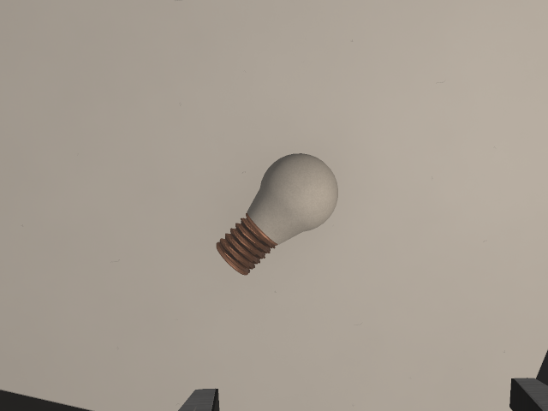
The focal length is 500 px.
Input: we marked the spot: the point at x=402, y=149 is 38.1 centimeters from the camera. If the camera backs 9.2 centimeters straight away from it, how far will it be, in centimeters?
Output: 47.3 centimeters.
